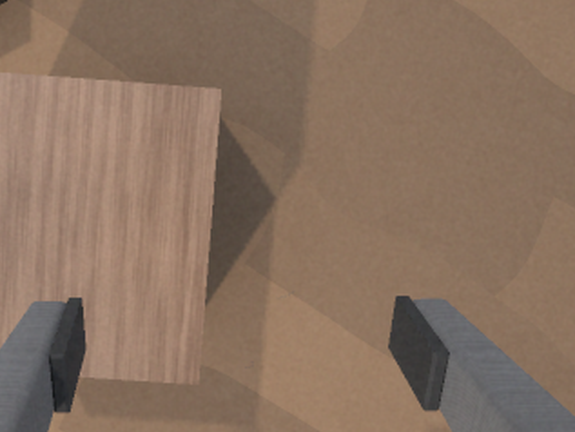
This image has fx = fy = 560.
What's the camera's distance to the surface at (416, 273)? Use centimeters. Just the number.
21.3

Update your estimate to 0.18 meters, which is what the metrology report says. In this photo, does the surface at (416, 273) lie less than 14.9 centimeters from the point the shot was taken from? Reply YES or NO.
NO

